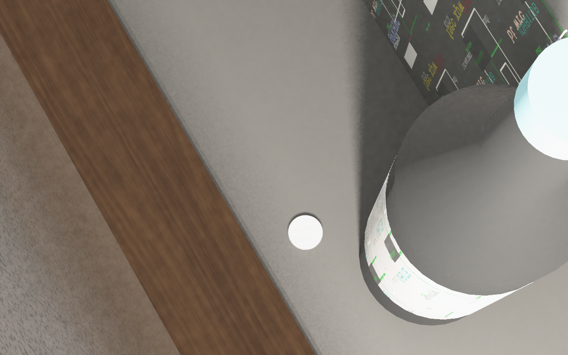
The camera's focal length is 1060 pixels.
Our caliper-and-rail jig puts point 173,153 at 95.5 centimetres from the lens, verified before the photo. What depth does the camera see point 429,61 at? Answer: 39.7 centimetres.
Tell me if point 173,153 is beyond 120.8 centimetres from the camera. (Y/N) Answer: N.
